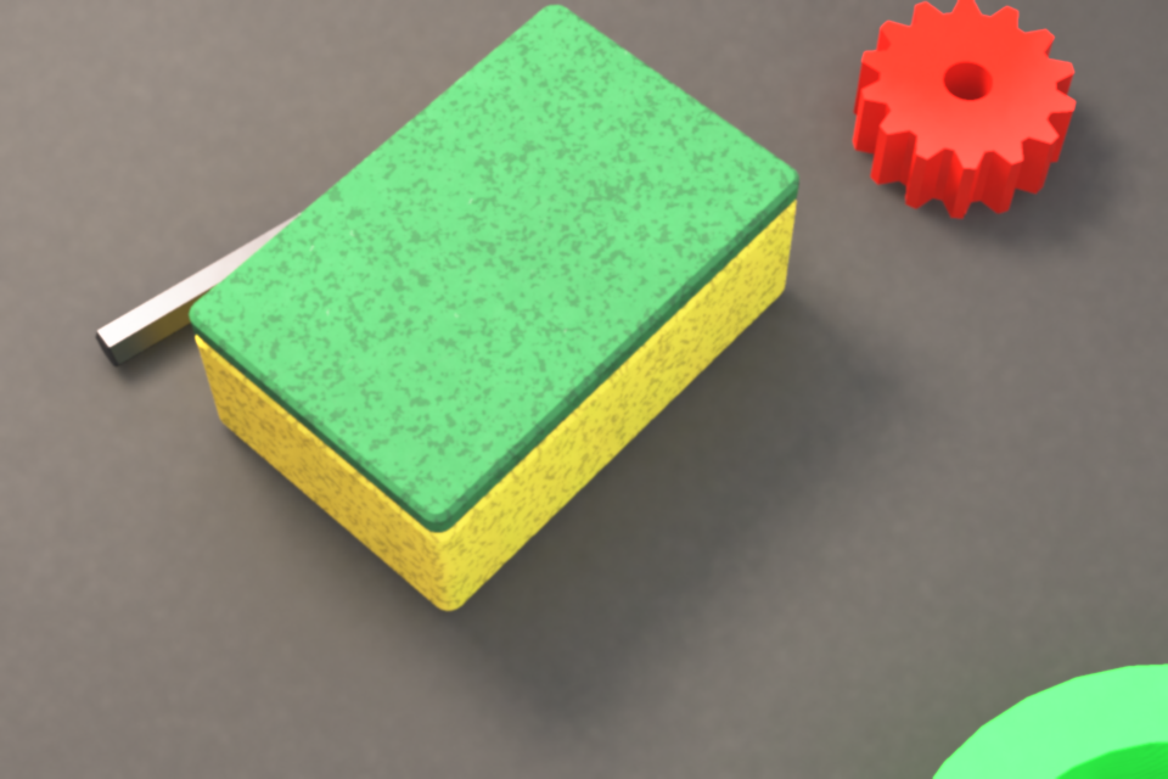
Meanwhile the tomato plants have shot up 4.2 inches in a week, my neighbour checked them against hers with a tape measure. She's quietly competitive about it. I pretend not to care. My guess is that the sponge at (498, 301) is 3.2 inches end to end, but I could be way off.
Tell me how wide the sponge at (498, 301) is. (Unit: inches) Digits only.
2.7
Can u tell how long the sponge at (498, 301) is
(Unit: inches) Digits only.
3.9
